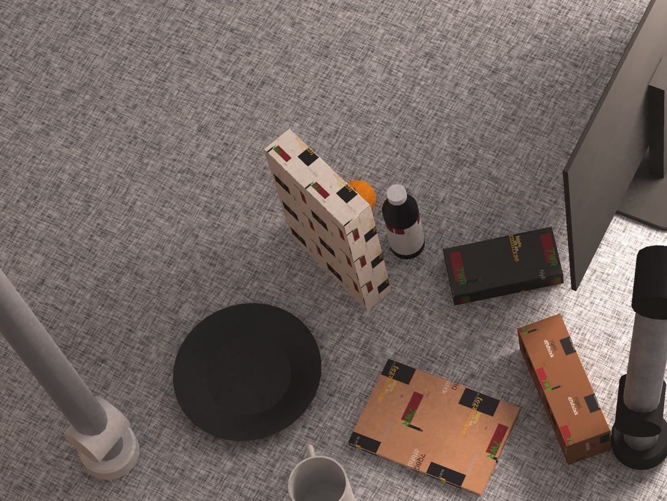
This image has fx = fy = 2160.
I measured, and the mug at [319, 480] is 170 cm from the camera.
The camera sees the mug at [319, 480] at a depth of 170 cm.
